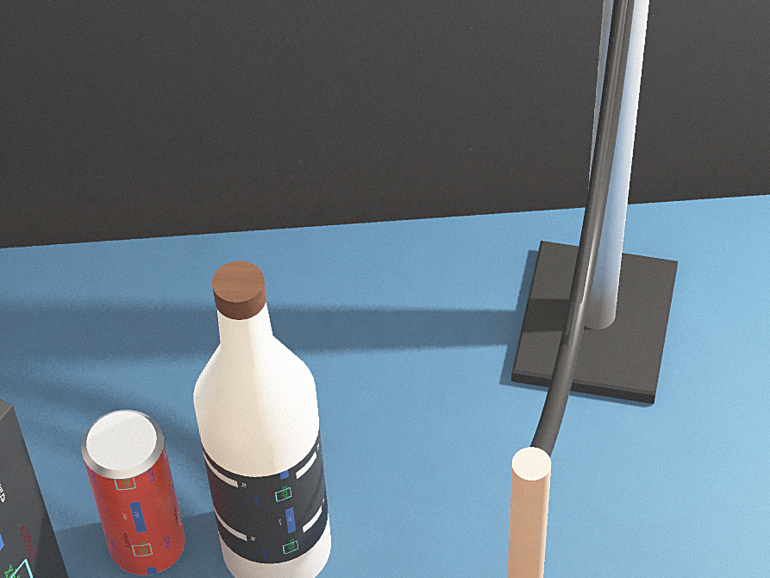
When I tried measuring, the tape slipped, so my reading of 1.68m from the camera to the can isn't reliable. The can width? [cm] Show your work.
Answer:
Distance ≈ 134.3 cm
Edge pixels: (95, 503), (173, 481)
Apparent size = √((173 - 95)² + (503 - 481)²) = 81 px
Focal length ≈ 2050 px
Physical size = distance · apparent size / focal length = 134.3 · 81 / 2050 = 5.3 cm
